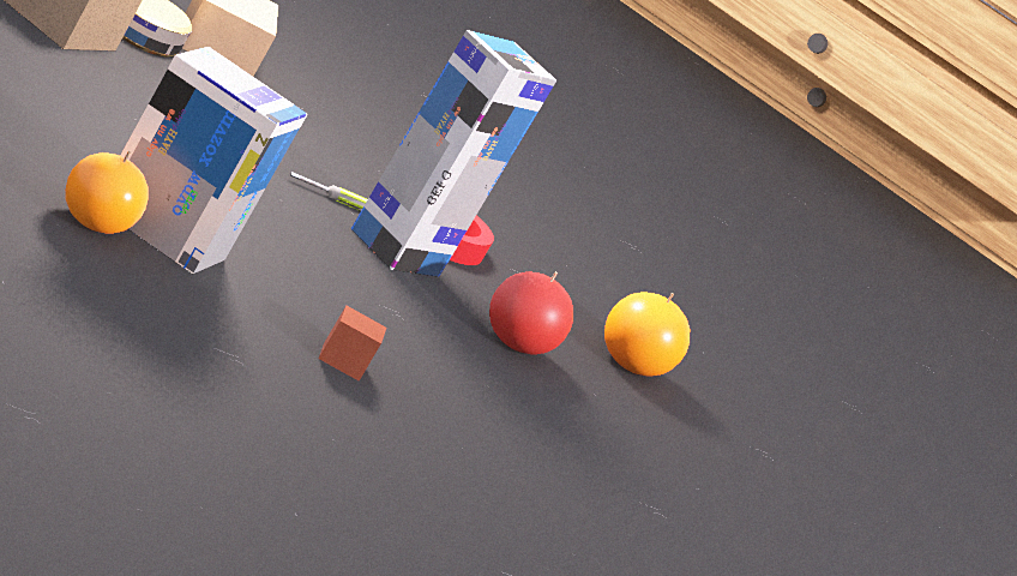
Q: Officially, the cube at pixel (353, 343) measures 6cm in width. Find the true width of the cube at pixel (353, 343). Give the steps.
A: Actual size ≈ 6.0 cm, as given
Answer: 6.0 cm
